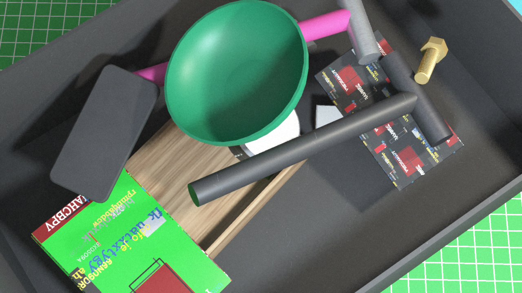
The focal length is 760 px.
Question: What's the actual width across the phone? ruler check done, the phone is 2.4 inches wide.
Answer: 2.4 inches

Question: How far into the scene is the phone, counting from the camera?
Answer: 28.4 inches

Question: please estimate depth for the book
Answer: 28.2 inches

